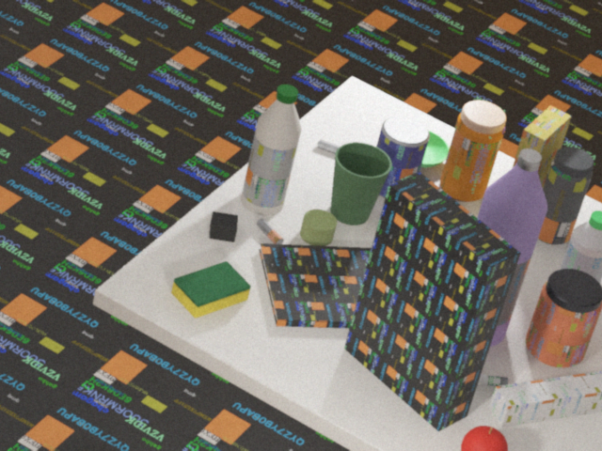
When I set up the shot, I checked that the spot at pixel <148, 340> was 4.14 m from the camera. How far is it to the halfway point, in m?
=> 2.07 m
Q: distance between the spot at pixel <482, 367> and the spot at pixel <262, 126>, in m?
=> 0.5 m
